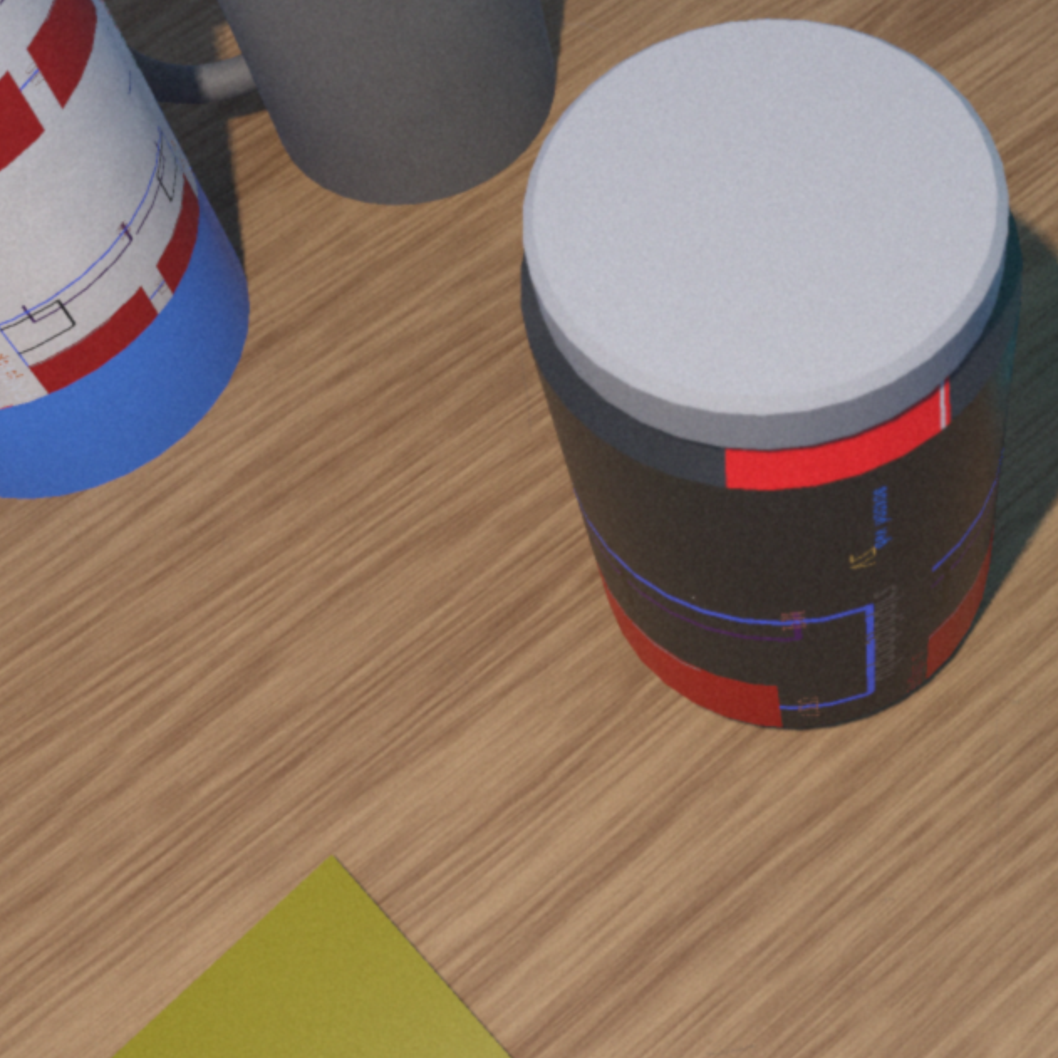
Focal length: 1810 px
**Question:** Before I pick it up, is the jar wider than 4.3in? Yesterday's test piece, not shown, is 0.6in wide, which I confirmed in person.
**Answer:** No

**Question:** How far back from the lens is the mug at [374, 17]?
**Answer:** 15.9in from the camera.

